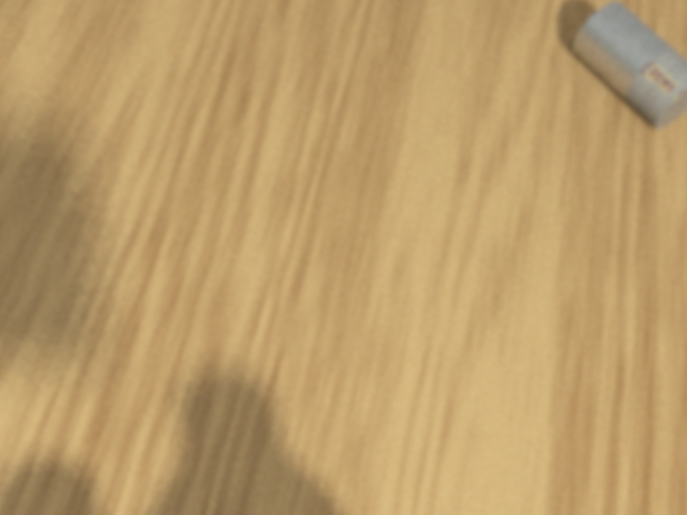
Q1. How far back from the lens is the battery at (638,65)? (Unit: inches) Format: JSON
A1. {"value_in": 17.2}

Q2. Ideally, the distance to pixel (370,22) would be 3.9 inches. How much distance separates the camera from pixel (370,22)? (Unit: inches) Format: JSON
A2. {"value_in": 17.7}

